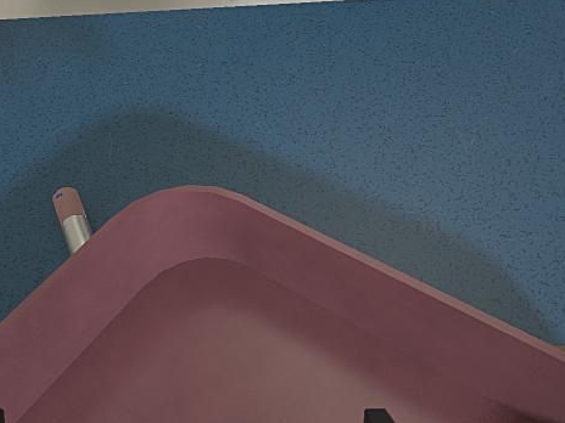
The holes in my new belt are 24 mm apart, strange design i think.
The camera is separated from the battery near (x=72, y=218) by 312 mm.
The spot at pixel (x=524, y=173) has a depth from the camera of 331 mm.
